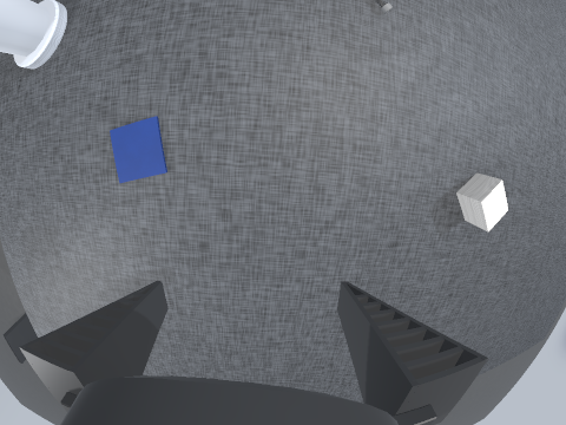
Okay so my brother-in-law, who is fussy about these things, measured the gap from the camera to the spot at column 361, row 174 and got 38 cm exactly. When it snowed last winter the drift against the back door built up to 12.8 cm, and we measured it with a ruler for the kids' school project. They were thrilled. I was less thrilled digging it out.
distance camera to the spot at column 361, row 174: 38 cm
